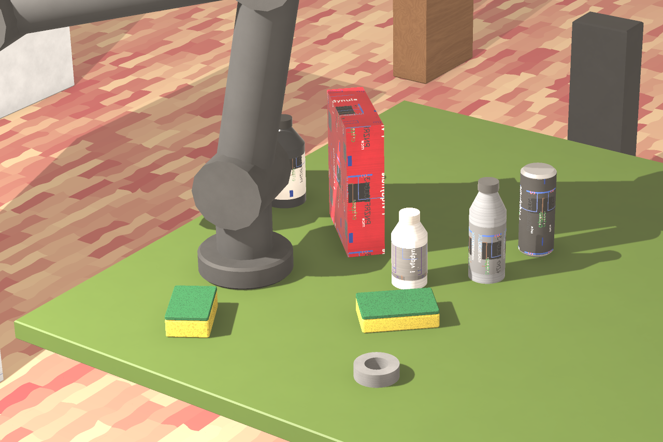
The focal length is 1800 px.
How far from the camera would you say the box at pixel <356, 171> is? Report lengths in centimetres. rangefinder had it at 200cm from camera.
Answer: 200
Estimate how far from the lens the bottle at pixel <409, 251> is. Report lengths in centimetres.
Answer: 195
